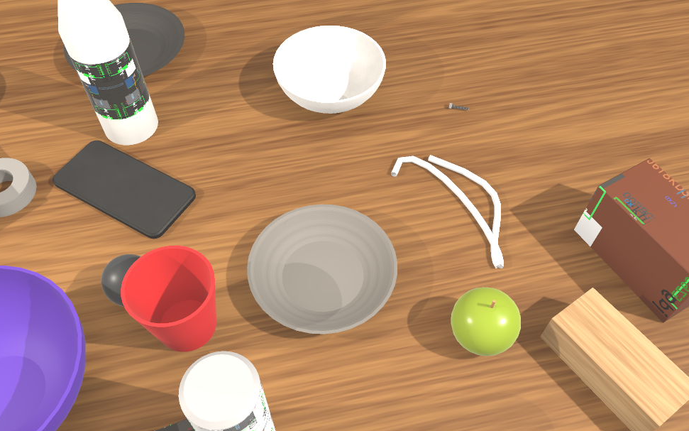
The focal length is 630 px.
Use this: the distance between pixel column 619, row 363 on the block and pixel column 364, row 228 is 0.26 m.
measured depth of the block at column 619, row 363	0.522 m
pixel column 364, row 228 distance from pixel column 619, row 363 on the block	0.26 m
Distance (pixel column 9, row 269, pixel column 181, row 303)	0.148 m
